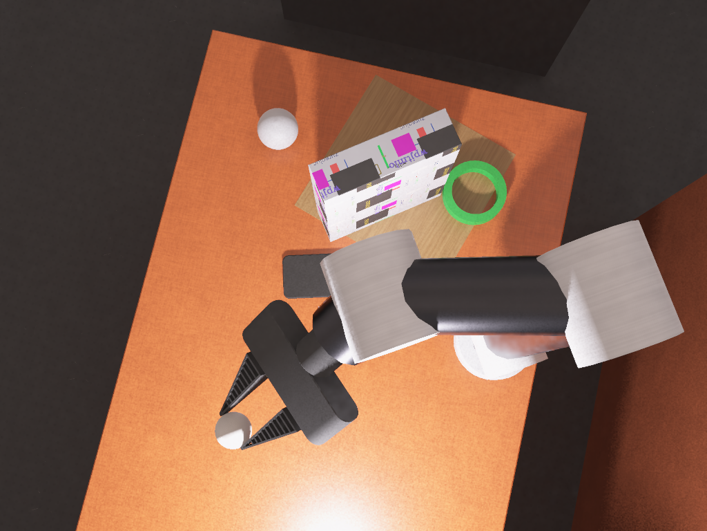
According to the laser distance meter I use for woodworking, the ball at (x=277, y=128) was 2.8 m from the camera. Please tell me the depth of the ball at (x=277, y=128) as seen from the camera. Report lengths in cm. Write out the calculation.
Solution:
Distance = 280.0 cm (as stated)
There's nothing to calculate: the depth is 280.0 cm.
